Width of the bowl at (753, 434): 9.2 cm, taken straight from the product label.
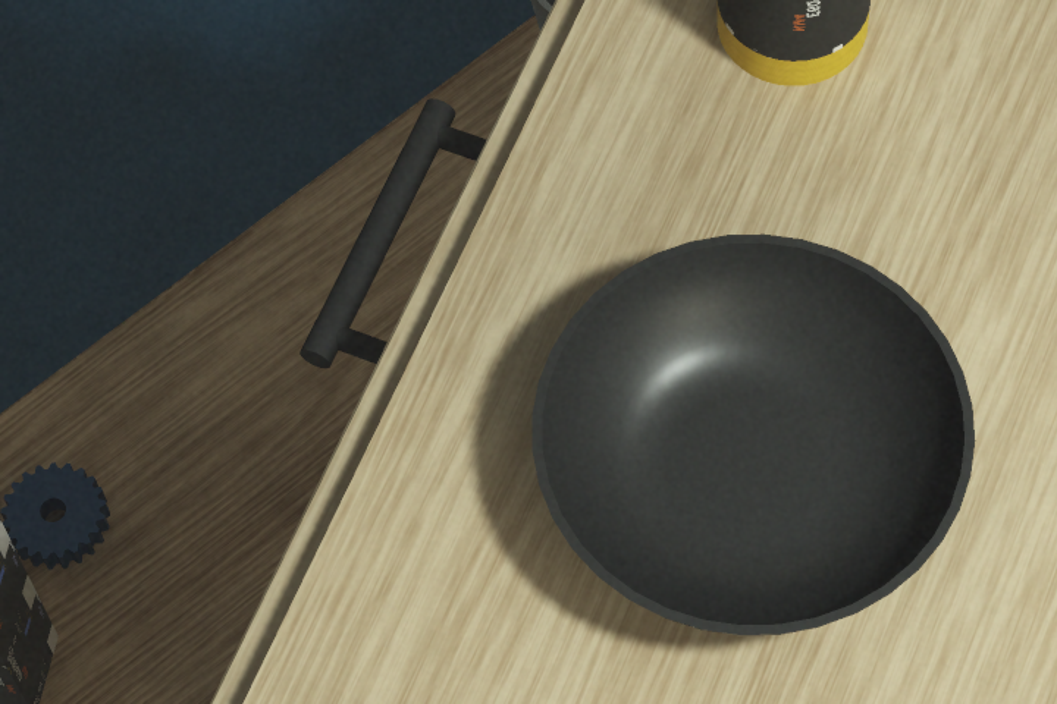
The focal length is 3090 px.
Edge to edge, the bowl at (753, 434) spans 9.2 cm.
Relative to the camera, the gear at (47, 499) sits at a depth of 94.6 cm.
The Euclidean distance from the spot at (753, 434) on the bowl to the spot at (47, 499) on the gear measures 34.6 cm.
